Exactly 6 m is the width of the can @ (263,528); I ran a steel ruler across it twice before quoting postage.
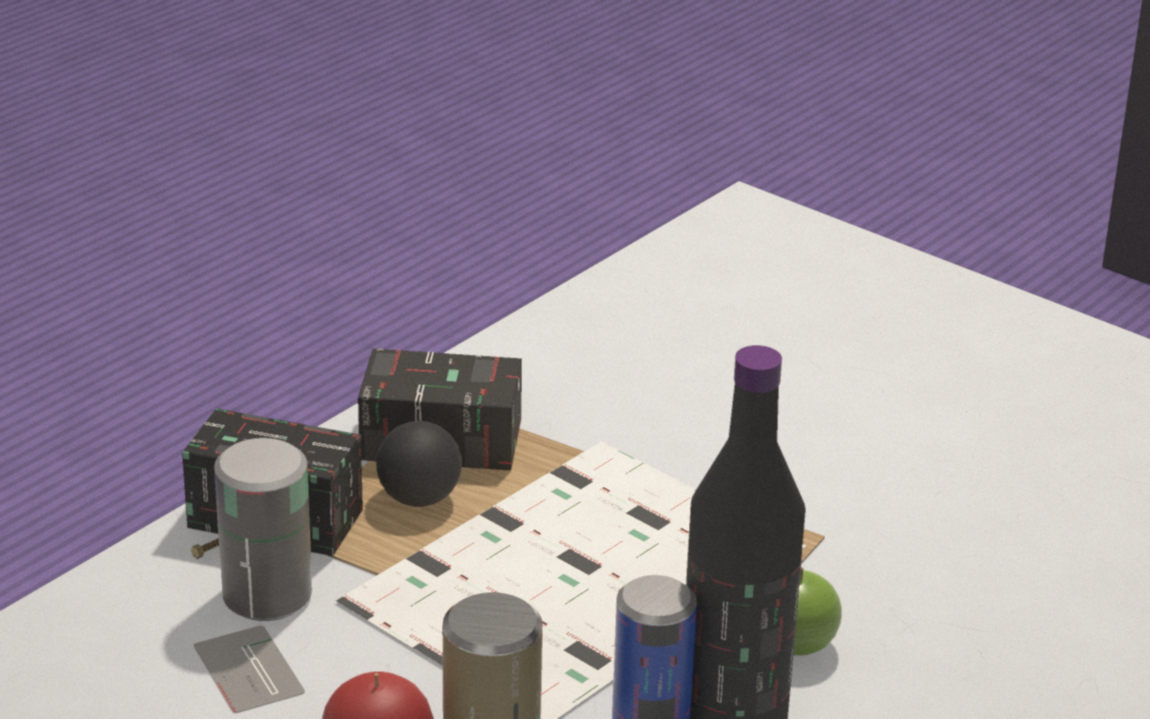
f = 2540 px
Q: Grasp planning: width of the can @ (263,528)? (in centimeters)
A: About 6 cm, going by the photo. Is 6 m a typo?
